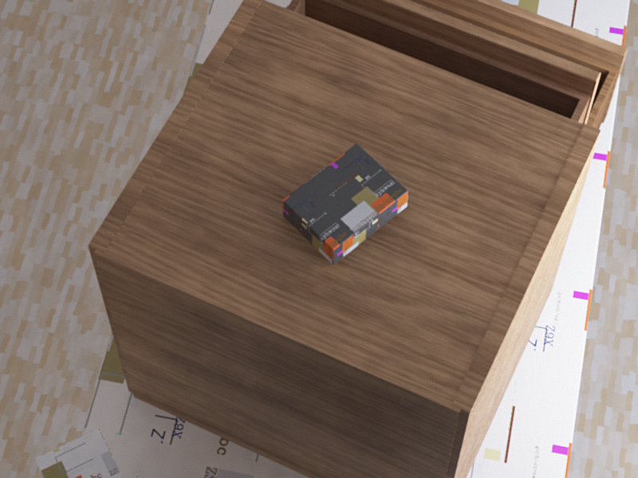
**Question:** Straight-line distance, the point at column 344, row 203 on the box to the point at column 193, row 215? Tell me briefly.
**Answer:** roughly 14 cm

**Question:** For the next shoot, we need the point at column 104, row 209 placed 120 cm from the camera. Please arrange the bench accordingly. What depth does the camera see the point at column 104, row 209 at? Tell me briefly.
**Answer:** Somewhere near 245 cm.

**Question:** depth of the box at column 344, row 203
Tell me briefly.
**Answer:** Its depth is about 134 cm.

